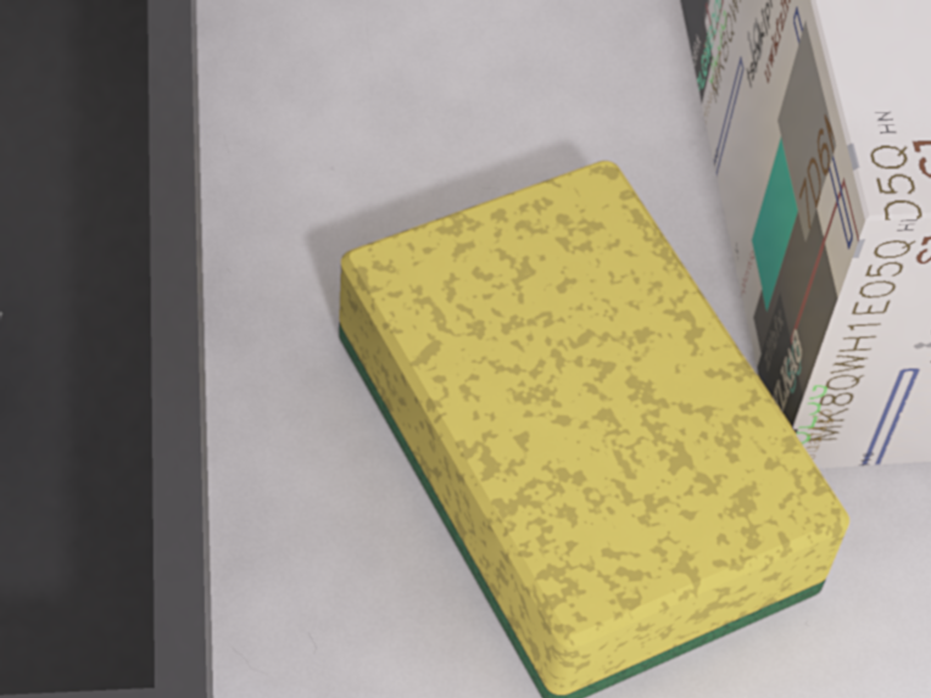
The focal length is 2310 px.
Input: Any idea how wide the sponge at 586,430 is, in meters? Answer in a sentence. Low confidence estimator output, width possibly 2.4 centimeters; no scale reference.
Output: The width across the sponge at 586,430 works out to 0.076 metres.
